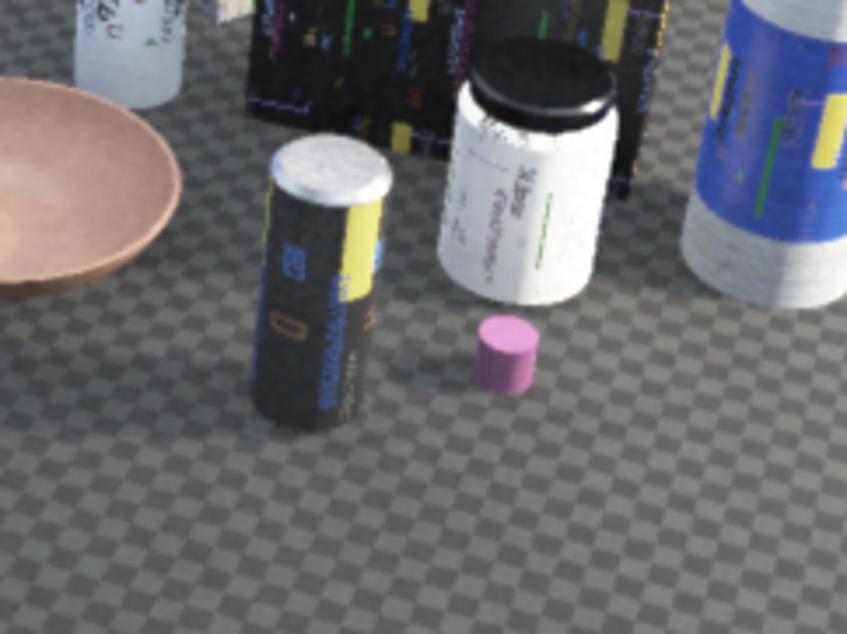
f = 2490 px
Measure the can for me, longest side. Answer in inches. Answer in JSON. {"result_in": 5.5}
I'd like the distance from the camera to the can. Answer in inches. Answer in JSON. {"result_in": 42.9}
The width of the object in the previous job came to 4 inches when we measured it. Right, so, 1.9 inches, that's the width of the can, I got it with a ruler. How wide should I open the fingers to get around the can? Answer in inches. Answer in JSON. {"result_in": 1.9}
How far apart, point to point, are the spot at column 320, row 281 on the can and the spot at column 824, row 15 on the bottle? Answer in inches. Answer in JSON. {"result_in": 10.2}
